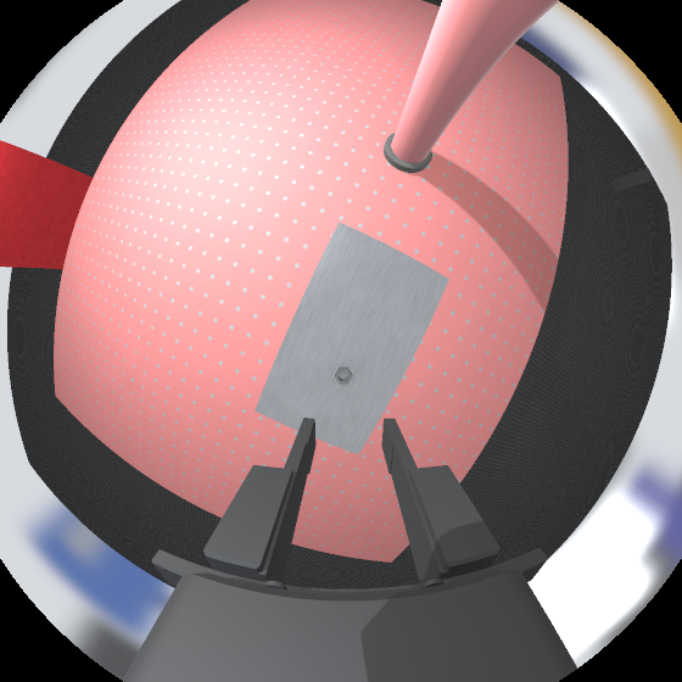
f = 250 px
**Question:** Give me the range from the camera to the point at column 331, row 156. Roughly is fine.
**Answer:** 37 cm

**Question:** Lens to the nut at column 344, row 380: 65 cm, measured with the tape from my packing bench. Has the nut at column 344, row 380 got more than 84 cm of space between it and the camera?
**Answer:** no

